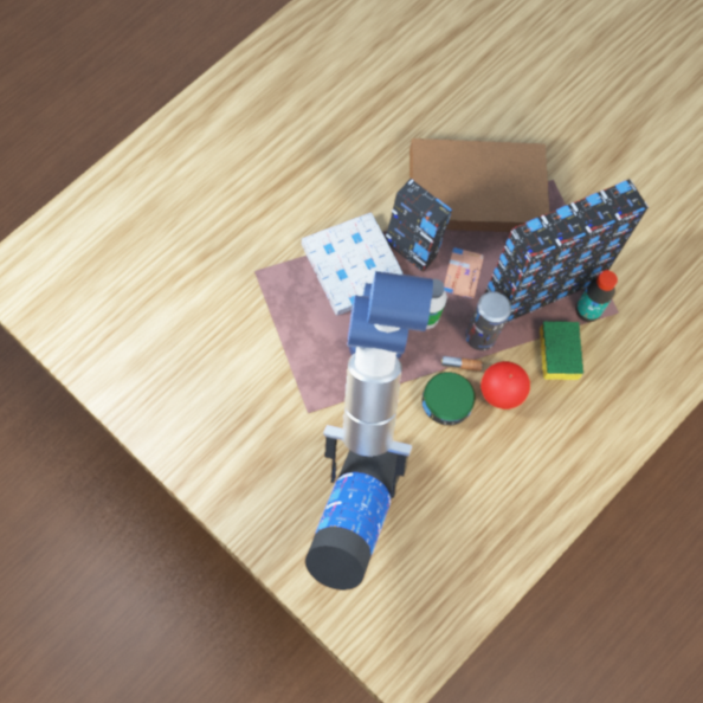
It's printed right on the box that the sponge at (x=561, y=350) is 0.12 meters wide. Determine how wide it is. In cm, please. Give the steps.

Physical size = 12.0 cm, as given
There's nothing to calculate: the width is 12.0 cm.
